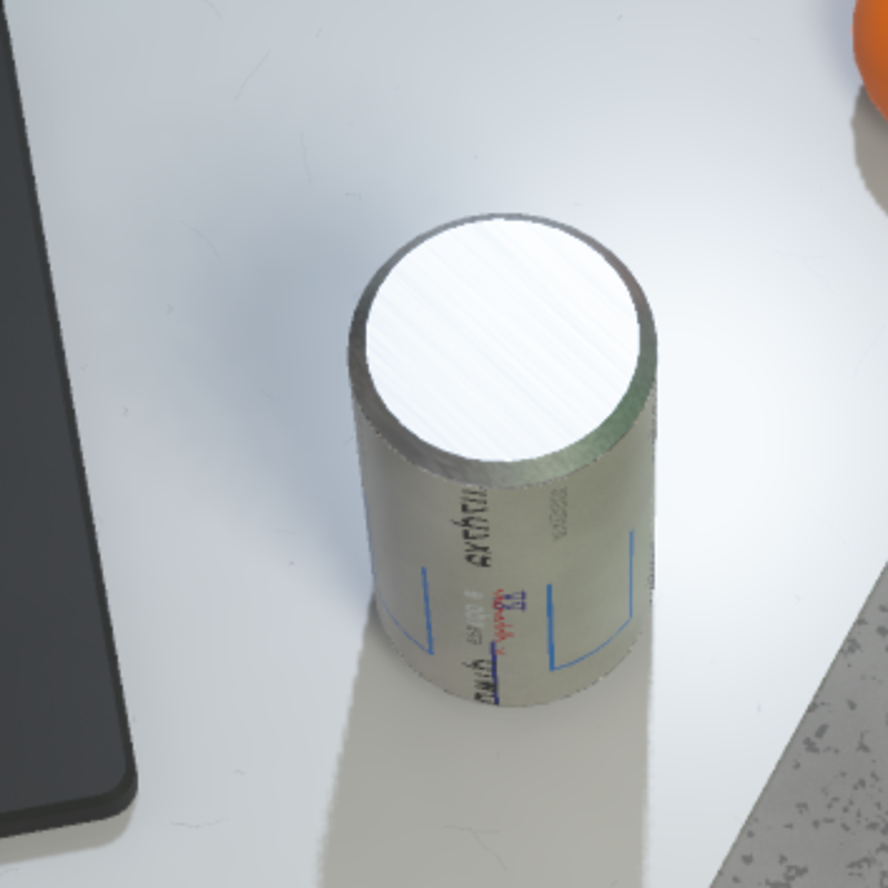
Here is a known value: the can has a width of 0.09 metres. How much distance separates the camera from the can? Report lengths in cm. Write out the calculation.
Actual size: about 9.0 cm (your figure)
Edge pixels: (359, 460), (655, 460)
Apparent size = 655 - 359 = 296 px
Focal length: about 4580 px
Distance from the camera = focal length * actual size / apparent size = 4580 * 9.0 / 296 = 139.3 cm
